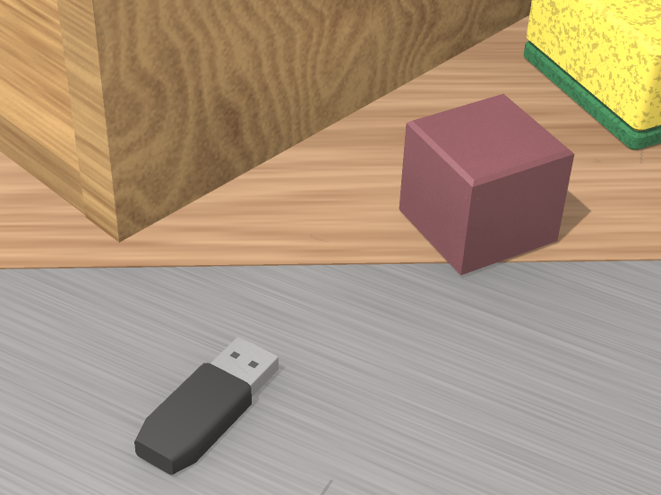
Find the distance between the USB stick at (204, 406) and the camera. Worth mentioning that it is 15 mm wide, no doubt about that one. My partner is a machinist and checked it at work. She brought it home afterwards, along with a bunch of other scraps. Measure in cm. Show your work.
Physical size = 1.5 cm, as given
Edge pixels: (184, 382), (228, 427)
Apparent size = sqrt((228 - 184)^2 + (427 - 382)^2) = 63 px
Focal length: about 1200 px
Depth = focal length * physical size / apparent size = 1200 * 1.5 / 63 = 28.6 cm
